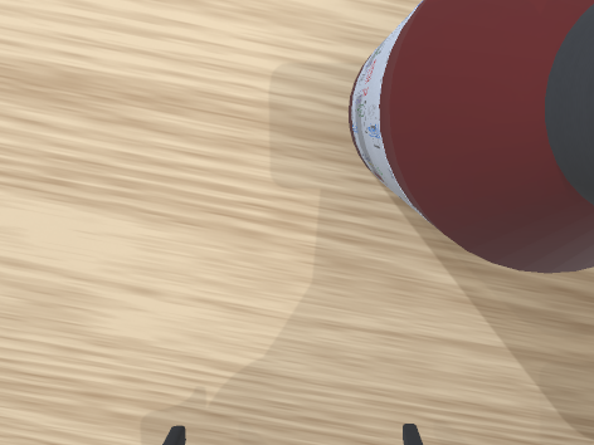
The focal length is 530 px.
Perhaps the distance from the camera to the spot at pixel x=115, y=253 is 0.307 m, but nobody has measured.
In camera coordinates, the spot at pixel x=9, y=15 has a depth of 0.176 m.
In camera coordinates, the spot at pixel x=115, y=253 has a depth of 0.19 m.
